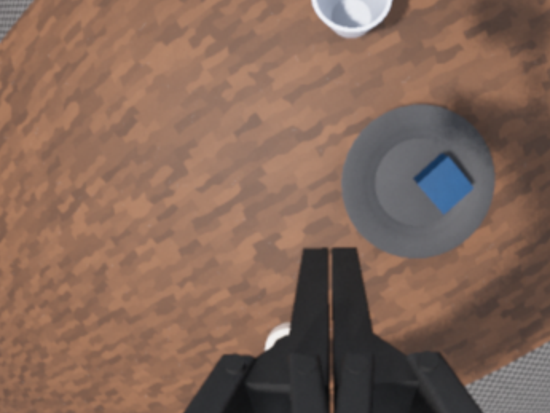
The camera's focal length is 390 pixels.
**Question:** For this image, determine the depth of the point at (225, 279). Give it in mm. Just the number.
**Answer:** 570

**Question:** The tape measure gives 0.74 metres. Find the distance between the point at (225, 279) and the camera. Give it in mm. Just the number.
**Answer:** 740

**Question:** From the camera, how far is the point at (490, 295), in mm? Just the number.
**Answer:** 651

